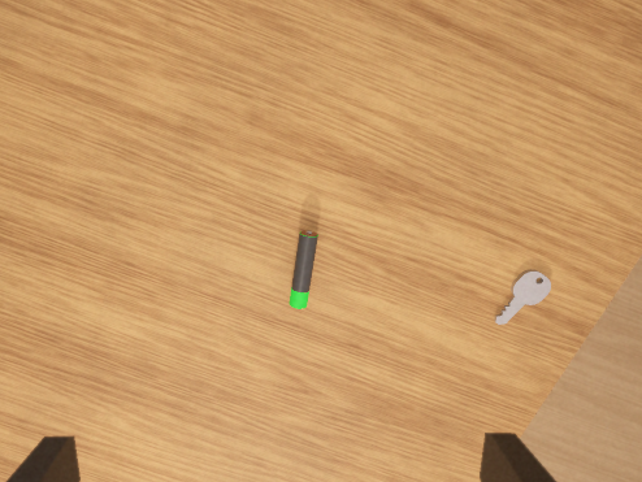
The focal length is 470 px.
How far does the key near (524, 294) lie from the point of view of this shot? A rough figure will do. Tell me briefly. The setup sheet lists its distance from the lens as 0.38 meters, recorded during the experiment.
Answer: According to the information above, 0.38 meters.
